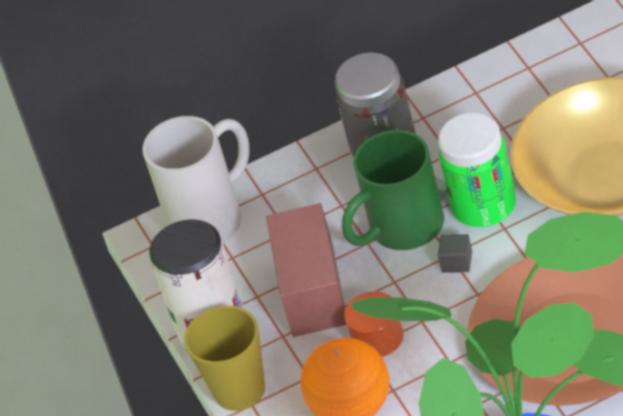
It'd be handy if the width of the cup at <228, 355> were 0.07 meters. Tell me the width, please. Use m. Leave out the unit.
0.06
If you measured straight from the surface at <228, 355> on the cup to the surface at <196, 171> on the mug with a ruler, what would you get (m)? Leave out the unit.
0.18
